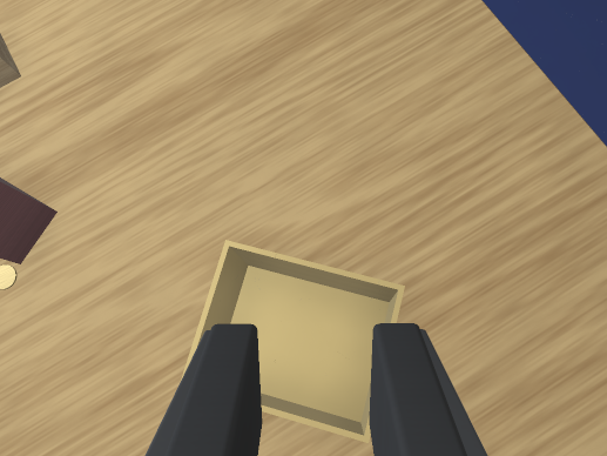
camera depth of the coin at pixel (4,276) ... 49 cm
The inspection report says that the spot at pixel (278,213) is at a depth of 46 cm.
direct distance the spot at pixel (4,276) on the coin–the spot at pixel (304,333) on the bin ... 27.9 cm
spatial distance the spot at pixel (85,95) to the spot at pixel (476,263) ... 40.7 cm
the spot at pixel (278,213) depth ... 46 cm
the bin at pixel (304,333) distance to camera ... 42.7 cm
